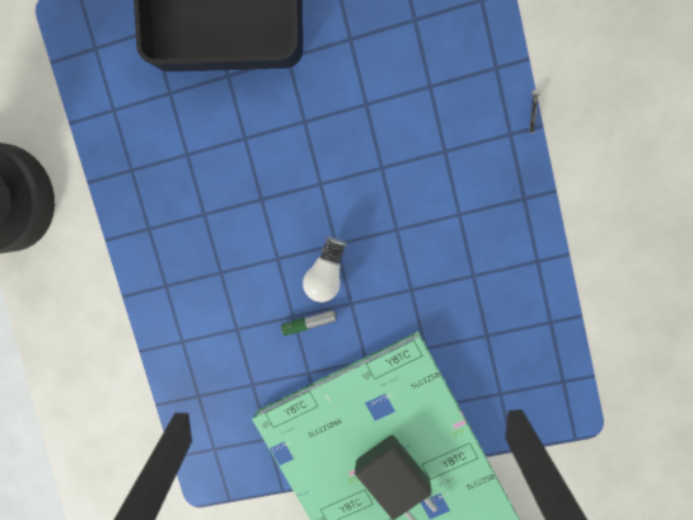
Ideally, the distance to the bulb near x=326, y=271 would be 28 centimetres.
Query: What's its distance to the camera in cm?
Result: 32.3
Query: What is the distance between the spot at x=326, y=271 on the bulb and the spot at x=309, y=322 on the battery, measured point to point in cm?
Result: 4.7
